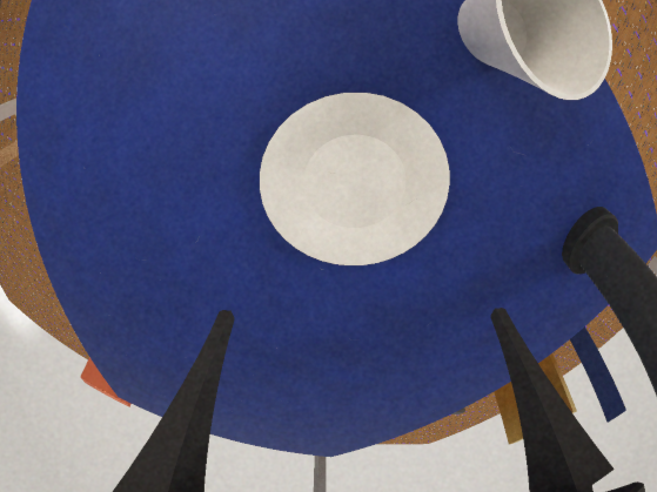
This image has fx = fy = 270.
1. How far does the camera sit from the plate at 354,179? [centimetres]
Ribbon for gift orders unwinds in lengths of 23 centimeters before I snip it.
19.7 centimeters or so.
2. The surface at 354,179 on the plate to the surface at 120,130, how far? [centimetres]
approx 21.3 centimeters
